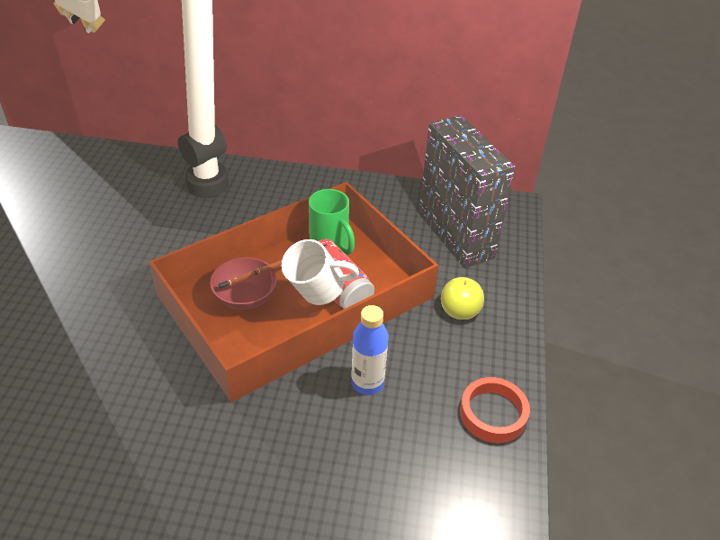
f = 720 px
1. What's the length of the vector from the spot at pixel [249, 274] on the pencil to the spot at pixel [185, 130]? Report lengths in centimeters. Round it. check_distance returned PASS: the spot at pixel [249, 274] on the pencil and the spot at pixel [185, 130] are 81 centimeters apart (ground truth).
The distance from the spot at pixel [249, 274] on the pencil to the spot at pixel [185, 130] is 81 centimeters.
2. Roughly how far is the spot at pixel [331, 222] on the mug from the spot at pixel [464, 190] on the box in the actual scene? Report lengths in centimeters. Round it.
A straight line from the spot at pixel [331, 222] on the mug to the spot at pixel [464, 190] on the box would be 28 centimeters long.
